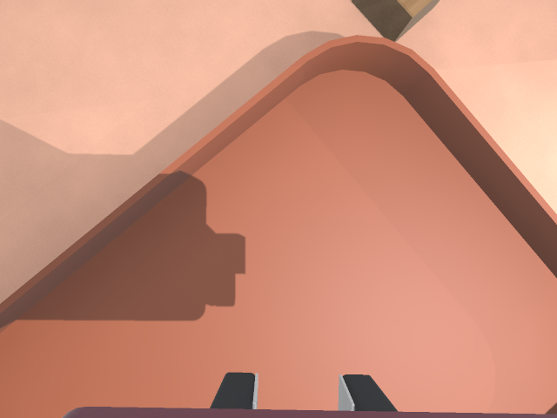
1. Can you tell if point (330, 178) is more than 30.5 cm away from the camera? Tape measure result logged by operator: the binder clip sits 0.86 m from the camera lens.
no
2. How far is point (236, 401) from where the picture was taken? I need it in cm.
10.9 cm
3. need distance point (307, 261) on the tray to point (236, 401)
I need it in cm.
11.8 cm
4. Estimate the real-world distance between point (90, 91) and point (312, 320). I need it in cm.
16.8 cm
